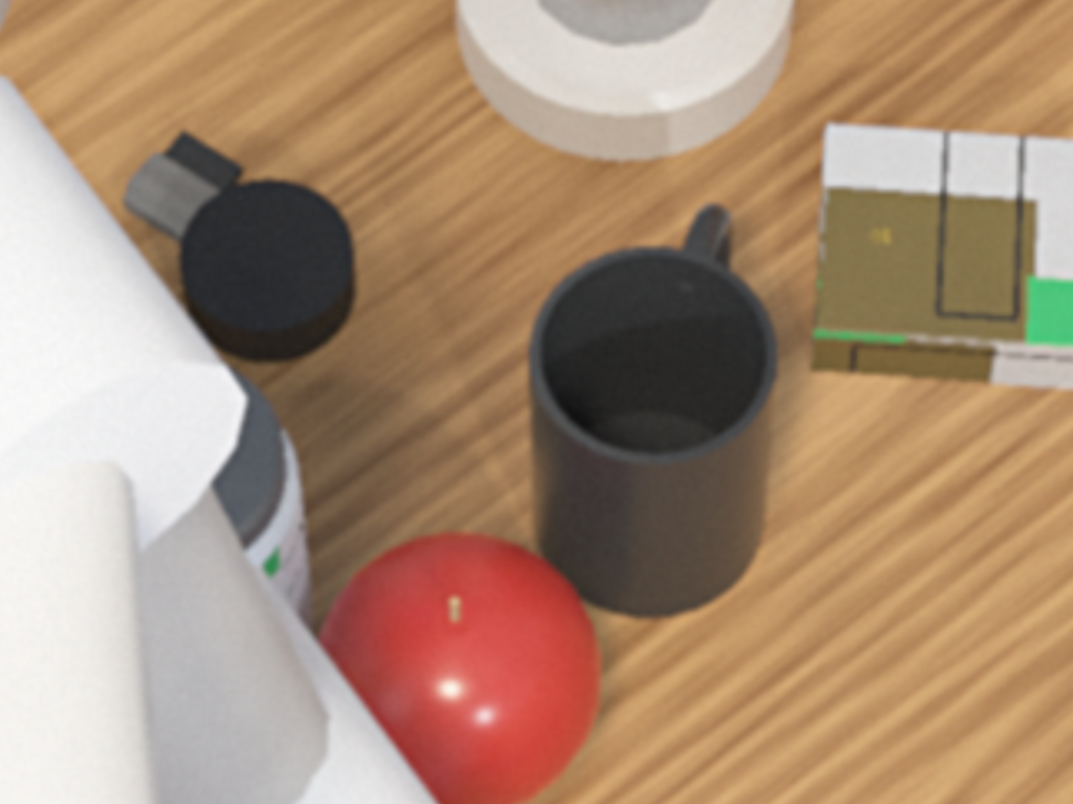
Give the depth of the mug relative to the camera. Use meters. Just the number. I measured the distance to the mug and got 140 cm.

1.4

